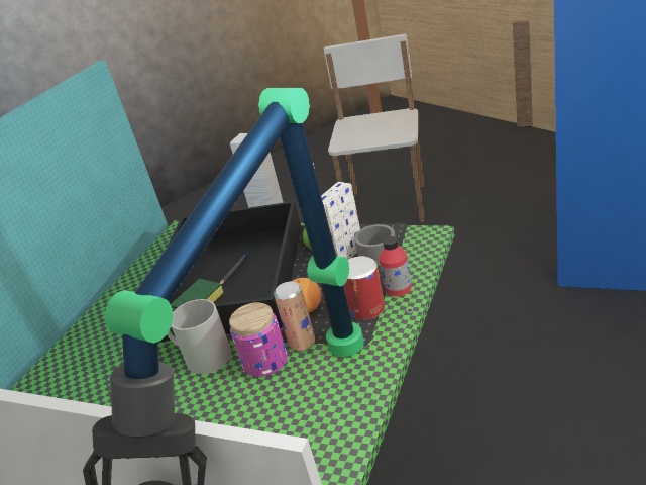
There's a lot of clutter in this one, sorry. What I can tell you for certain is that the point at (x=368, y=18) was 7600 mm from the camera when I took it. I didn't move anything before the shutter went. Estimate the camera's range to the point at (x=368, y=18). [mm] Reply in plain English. The stated value is 7600 mm.
